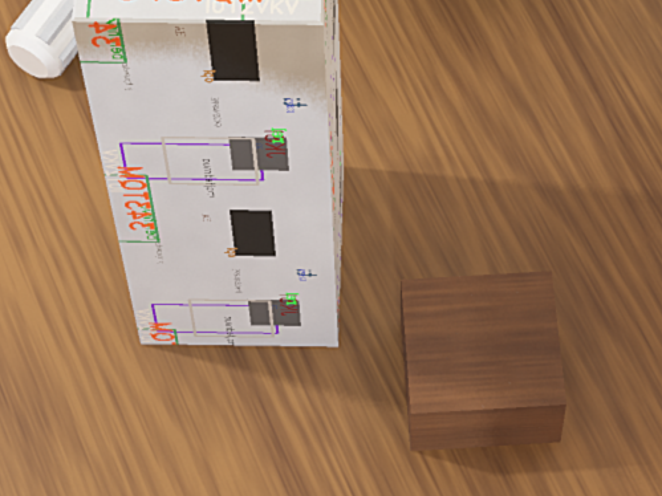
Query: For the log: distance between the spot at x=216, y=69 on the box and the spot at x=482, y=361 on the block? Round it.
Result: About 17 centimetres, straight-line.
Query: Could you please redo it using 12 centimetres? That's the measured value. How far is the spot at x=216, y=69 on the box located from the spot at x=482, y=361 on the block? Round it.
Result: It's 12 centimetres, as stated.
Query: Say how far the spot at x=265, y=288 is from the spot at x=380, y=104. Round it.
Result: It comes to 8 centimetres.
